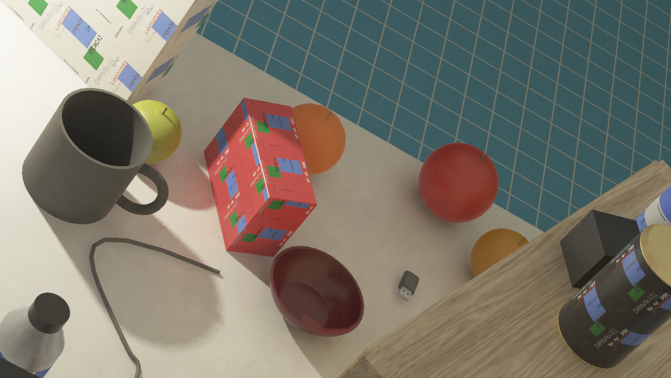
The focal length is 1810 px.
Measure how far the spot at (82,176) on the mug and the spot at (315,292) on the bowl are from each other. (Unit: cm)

approx 27.4 cm

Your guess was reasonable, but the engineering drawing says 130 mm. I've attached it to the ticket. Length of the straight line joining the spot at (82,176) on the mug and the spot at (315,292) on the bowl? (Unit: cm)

13 cm

